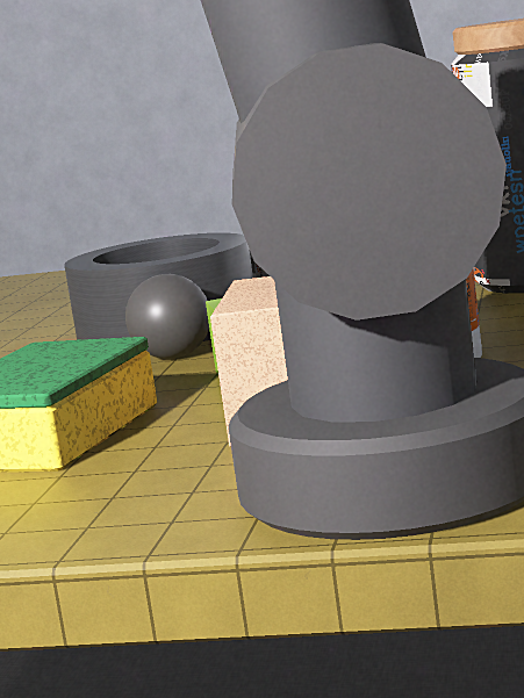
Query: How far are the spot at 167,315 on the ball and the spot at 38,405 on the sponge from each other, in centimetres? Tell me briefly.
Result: They're about 17.3 centimeters apart.
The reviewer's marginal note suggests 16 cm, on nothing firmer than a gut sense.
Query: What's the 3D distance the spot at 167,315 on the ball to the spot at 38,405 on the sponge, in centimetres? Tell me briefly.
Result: approx 17.3 centimeters
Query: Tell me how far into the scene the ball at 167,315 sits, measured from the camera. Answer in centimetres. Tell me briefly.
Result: I'd estimate 76.9 centimeters.
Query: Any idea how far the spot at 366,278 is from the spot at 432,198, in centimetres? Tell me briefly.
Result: roughly 3.3 centimeters
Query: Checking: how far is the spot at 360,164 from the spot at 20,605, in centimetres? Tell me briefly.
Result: About 19.2 centimeters, straight-line.
